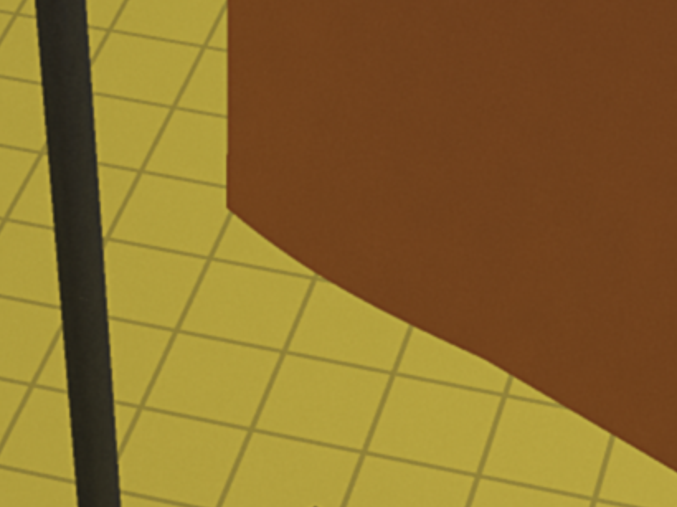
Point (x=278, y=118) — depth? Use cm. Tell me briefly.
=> 44.8 cm.
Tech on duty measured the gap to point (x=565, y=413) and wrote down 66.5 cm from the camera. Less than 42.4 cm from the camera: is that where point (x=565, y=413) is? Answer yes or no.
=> No
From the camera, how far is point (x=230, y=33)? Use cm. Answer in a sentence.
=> It's 40.8 cm away.
